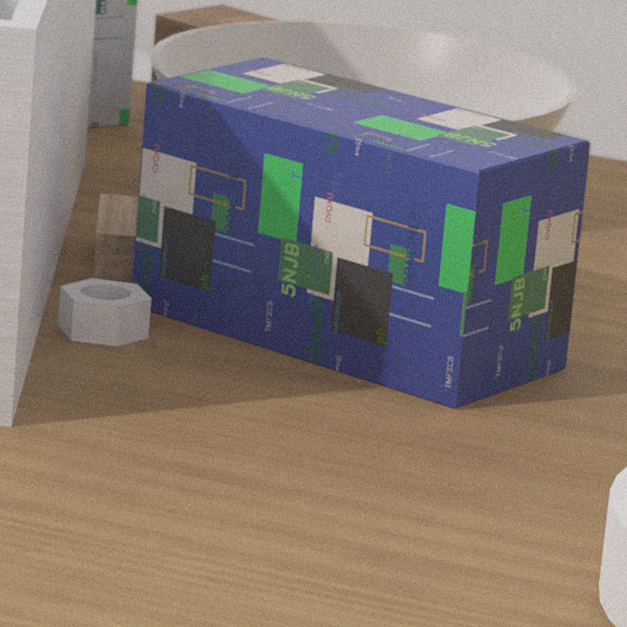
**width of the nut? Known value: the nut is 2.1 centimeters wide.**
2.1 centimeters wide.

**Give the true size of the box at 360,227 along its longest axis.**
It's 10.5 centimeters long.

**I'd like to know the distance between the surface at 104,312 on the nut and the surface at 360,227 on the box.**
I get 6.3 centimeters.

